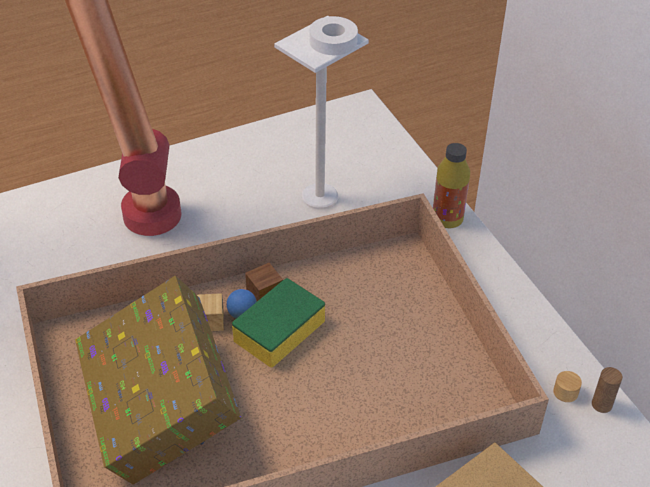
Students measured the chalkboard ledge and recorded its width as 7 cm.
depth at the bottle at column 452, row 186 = 155 cm
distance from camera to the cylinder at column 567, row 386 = 137 cm
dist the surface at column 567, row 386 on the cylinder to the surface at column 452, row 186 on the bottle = 35 cm
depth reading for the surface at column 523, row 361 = 133 cm
